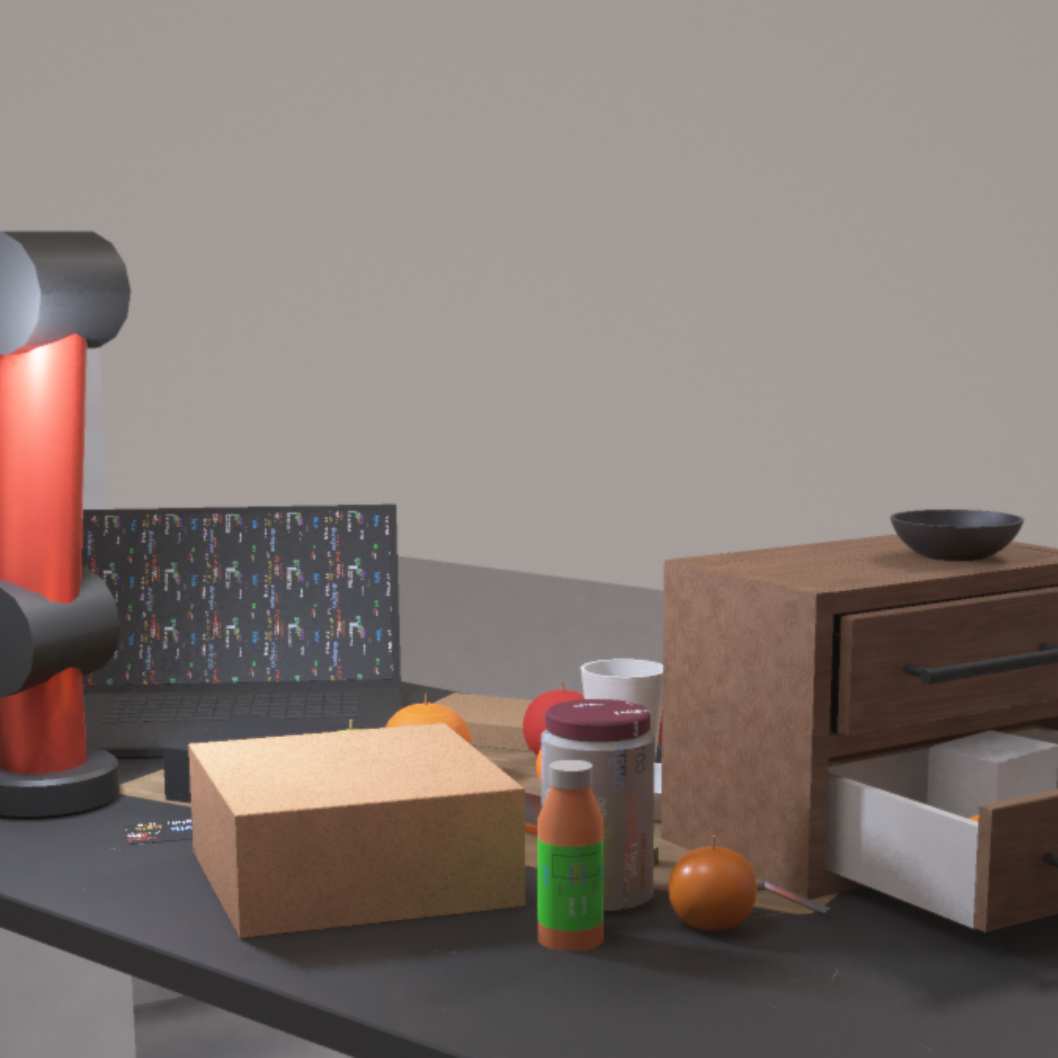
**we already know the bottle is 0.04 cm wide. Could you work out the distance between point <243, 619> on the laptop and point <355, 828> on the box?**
About 0.78 meters.

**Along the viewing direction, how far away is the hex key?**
About 1.44 meters.

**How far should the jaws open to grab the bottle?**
Roughly 0.04 meters. The 0.04 cm figure must have the wrong number or unit.

